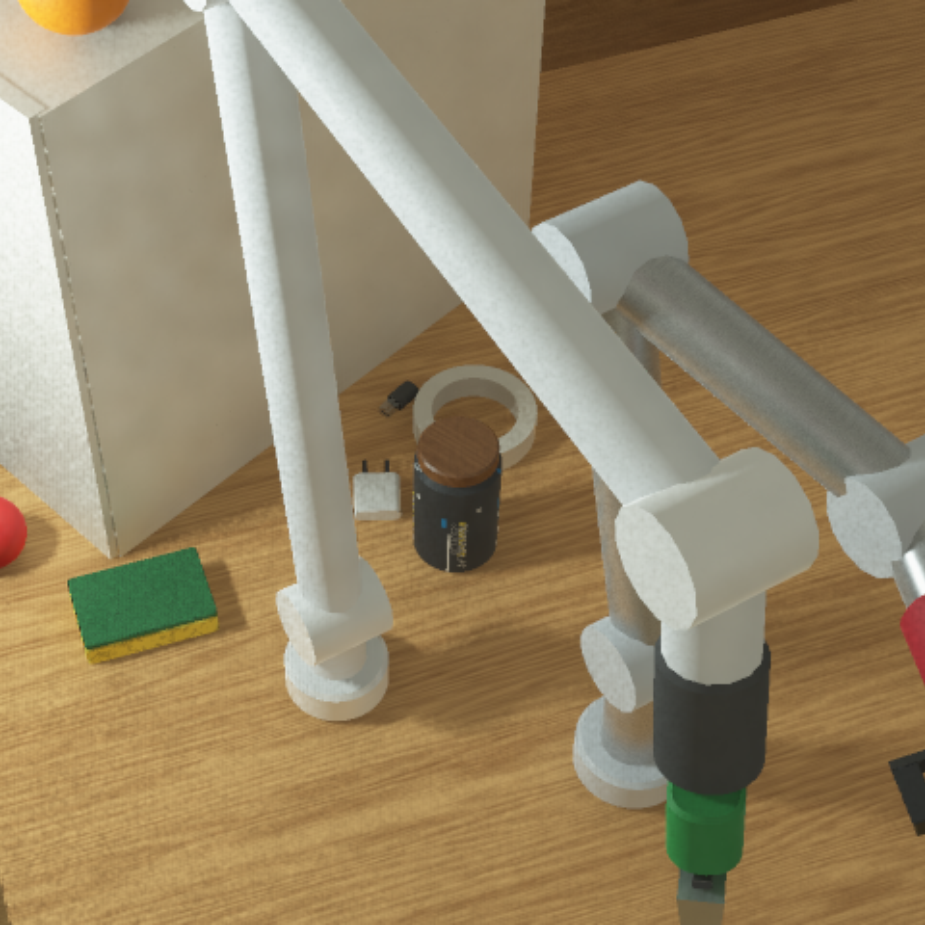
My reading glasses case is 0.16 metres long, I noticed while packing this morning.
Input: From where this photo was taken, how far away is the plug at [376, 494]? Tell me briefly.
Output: It's about 1.62 metres away.
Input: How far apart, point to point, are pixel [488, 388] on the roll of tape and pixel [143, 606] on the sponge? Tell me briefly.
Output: Somewhere around 0.38 metres.
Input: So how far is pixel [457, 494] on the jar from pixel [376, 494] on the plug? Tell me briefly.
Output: It comes to 0.14 metres.
